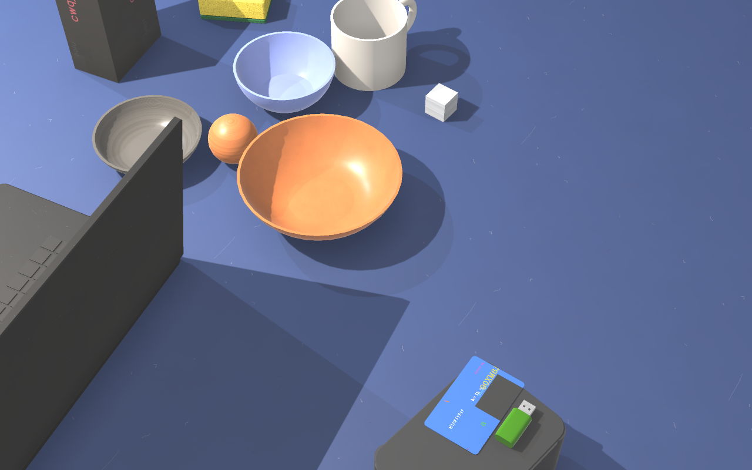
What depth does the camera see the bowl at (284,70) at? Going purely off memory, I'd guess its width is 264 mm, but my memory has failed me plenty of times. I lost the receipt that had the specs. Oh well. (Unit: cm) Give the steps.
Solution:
Real size ≈ 11.9 cm
Edges: (233, 72), (333, 72)
Size in the image = 333 − 233 = 100 px
Focal length ≈ 1060 px
Distance from the camera = focal length × real size / size in the image = 1060 × 11.9 / 100 = 126.1 cm
